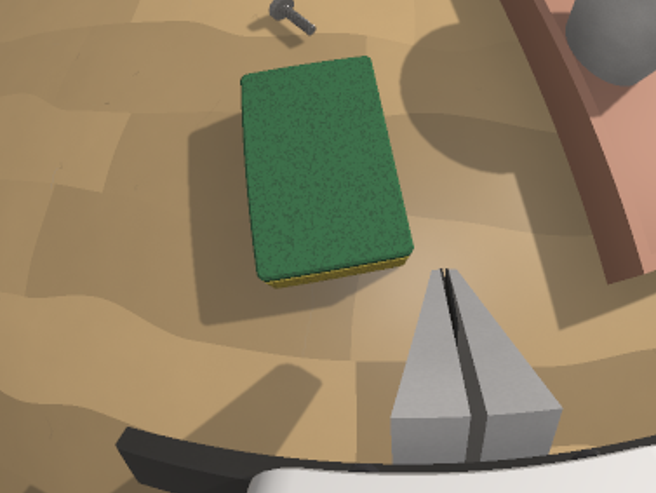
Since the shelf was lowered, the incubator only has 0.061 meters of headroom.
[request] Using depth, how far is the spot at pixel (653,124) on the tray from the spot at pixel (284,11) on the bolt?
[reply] about 0.211 meters
